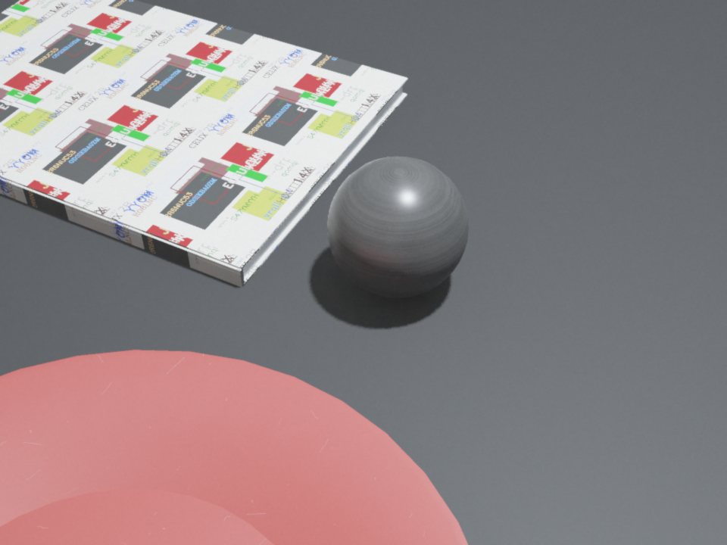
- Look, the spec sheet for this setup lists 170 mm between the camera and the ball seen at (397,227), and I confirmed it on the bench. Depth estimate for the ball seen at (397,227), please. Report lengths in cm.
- 17 centimeters
